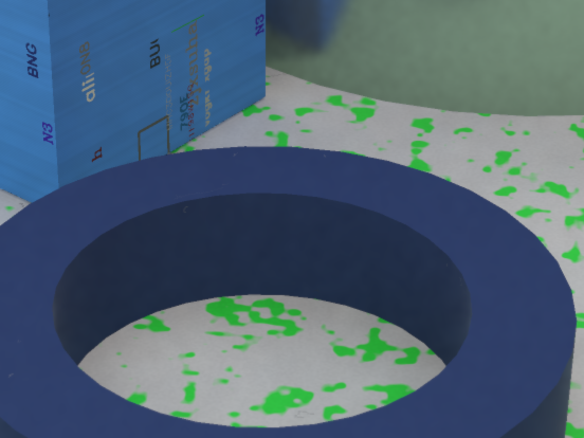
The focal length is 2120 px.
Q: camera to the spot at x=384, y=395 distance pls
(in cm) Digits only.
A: 40
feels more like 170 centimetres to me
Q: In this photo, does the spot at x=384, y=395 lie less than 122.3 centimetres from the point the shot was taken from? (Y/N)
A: Y
